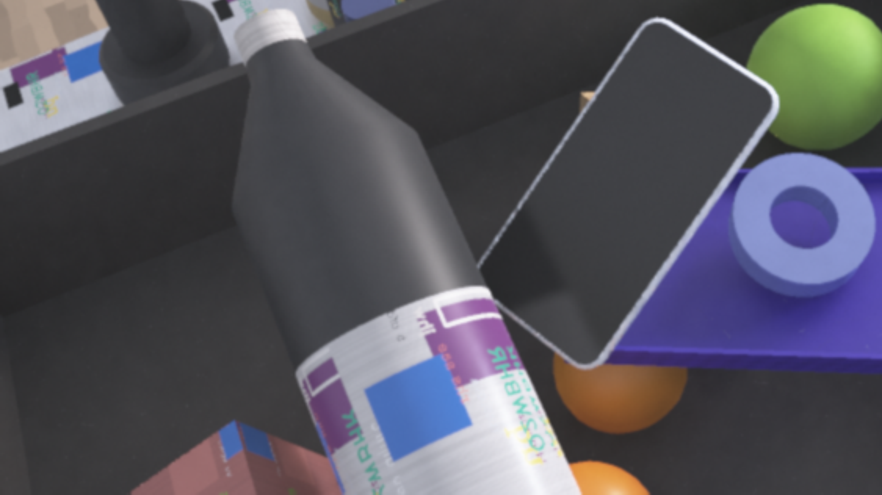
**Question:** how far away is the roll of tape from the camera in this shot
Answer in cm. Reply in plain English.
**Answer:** Roughly 58.7 cm.

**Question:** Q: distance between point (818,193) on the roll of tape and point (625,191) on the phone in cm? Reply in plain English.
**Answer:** Around 9.5 cm, point to point.

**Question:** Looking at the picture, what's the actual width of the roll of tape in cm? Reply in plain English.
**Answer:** roughly 6.4 cm

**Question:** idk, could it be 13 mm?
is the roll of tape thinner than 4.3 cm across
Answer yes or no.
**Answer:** no

